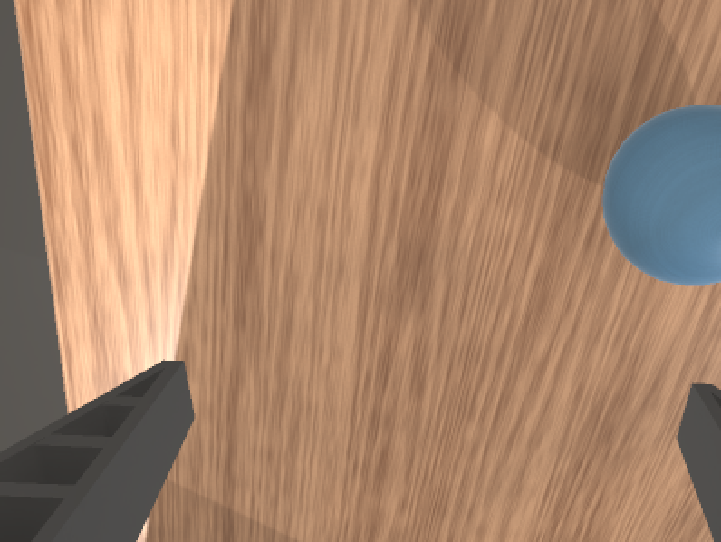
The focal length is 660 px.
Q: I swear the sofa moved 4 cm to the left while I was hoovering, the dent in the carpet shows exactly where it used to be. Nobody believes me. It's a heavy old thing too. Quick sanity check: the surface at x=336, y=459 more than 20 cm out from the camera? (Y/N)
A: Y
